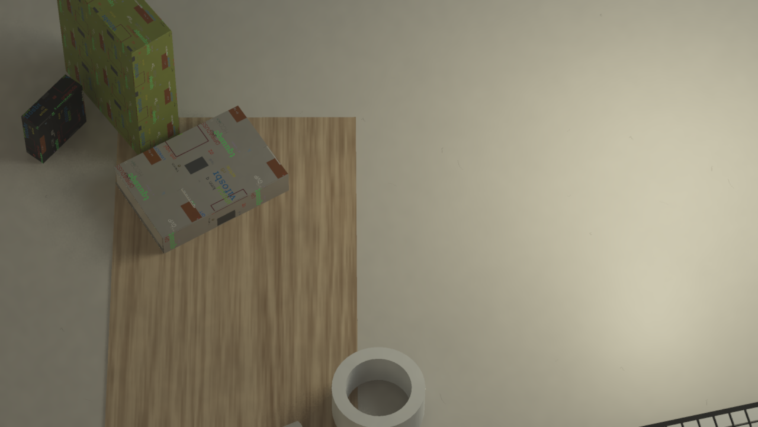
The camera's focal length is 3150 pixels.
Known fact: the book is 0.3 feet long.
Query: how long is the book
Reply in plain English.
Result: The true length of the book, not its pixel size, is 0.3 feet.
